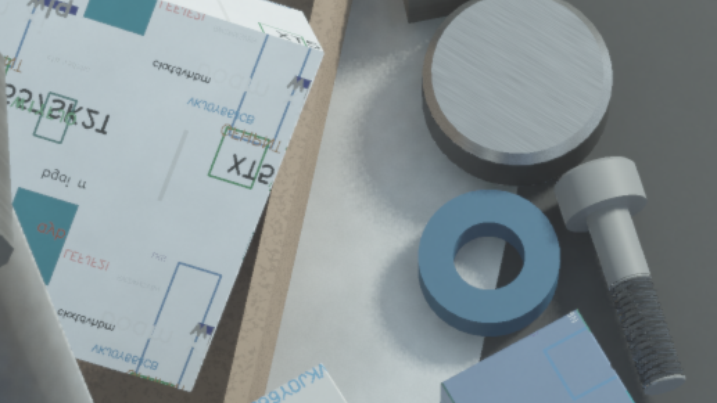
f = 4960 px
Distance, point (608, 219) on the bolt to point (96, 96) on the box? 0.26 m
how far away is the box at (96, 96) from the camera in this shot 2.08 m
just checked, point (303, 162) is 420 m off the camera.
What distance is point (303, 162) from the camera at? That 420 m doesn't fit this picture. I'd estimate 2.17 m.
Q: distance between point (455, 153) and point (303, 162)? 0.08 m
